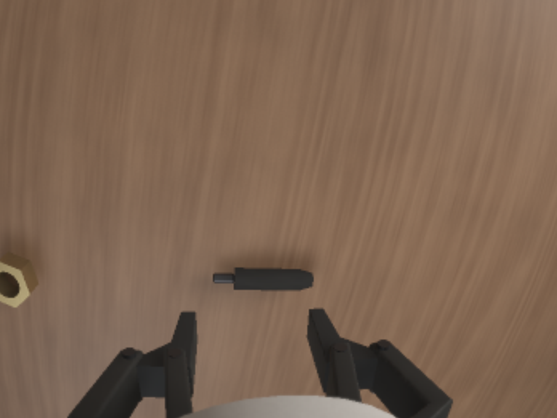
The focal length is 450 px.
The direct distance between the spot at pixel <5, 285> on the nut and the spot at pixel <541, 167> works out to 31.9 centimetres.
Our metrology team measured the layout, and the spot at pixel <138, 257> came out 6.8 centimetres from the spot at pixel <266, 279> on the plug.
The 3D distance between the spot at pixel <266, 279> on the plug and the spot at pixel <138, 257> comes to 6.8 centimetres.
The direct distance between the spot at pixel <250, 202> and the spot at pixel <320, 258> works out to 4.9 centimetres.
